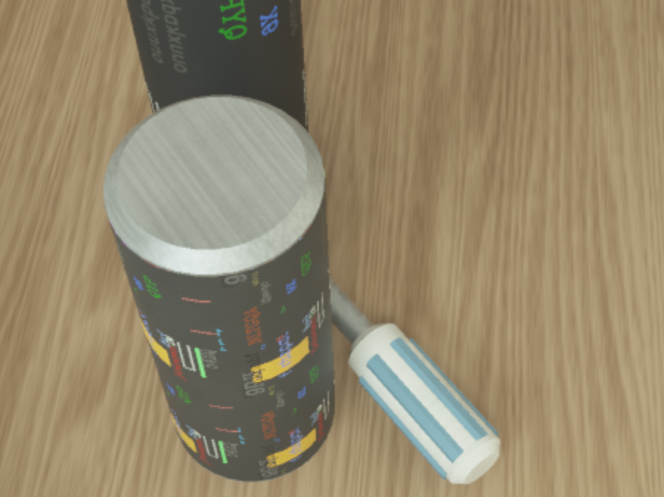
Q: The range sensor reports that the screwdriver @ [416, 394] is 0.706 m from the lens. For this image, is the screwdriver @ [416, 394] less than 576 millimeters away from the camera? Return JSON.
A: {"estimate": false}
